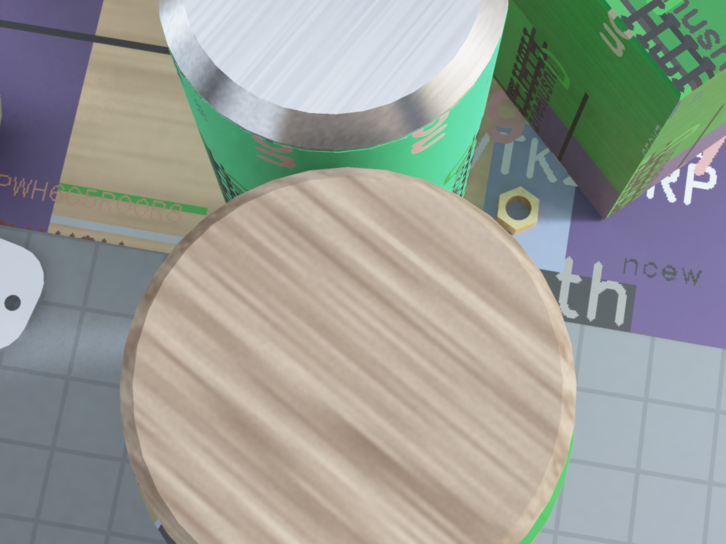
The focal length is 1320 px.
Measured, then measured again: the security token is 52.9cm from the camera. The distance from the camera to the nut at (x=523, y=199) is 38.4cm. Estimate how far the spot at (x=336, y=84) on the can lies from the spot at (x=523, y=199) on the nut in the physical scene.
About 16.5cm
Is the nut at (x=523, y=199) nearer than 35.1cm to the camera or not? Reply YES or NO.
NO
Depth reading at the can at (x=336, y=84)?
About 22.7cm
